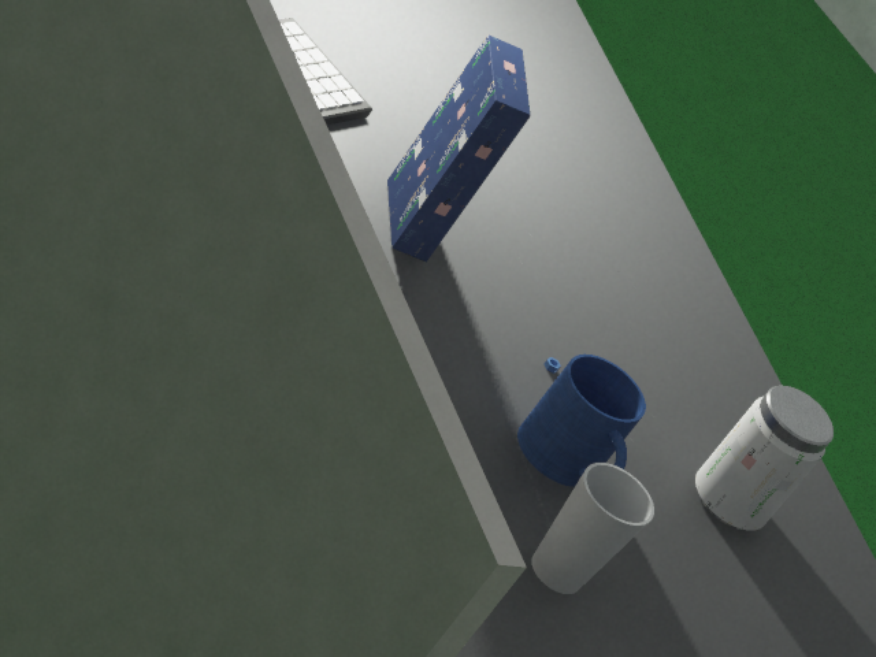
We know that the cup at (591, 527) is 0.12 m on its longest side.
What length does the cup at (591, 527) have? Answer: 0.12 m.
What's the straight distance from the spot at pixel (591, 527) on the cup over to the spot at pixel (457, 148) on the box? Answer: 0.43 m.
